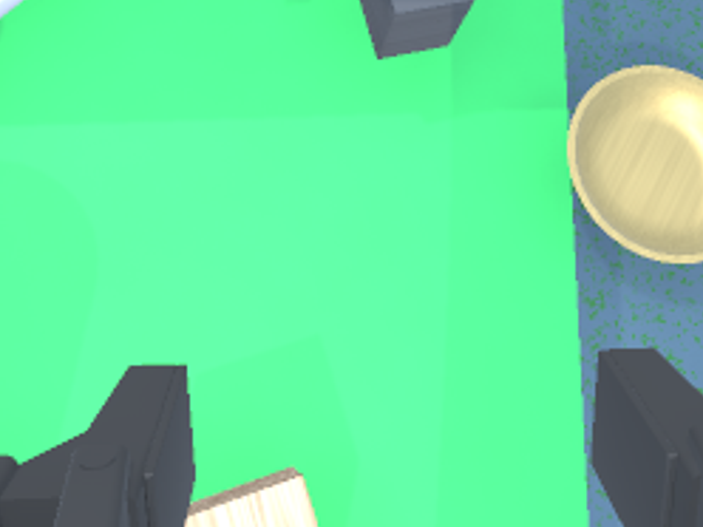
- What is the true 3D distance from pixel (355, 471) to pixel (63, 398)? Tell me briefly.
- Going straight from pixel (355, 471) to pixel (63, 398) covers 0.104 metres.
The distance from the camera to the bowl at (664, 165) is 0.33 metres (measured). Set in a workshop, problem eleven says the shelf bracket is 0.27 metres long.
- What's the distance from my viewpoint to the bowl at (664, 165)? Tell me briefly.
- Relative to the camera, the bowl at (664, 165) sits at a depth of 0.33 metres.
